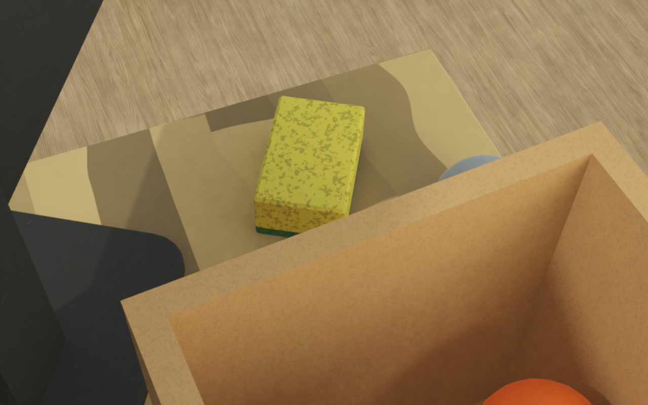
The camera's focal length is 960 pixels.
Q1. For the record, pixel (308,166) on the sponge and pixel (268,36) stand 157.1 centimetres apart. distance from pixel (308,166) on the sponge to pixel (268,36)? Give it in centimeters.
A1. It comes to 157.1 centimetres.

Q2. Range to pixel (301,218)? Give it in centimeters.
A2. 70.6 centimetres.

